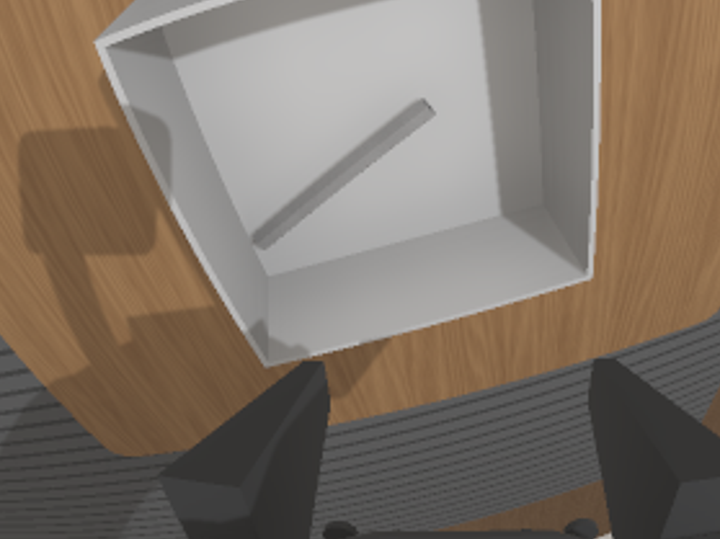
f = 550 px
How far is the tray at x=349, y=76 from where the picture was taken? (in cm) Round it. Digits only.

17

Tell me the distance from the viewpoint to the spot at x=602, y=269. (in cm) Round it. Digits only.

25

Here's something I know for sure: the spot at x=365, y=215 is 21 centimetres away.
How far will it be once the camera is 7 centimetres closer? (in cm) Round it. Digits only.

14

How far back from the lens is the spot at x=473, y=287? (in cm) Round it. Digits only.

19

